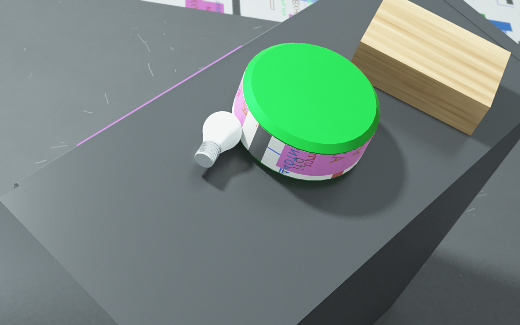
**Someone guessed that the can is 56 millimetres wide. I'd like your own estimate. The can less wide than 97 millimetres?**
yes

